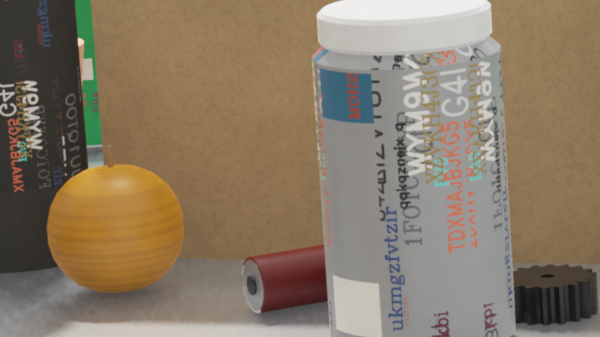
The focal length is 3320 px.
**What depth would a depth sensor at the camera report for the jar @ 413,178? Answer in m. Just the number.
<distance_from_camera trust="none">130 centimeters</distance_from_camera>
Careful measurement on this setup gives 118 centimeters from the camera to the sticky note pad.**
1.38

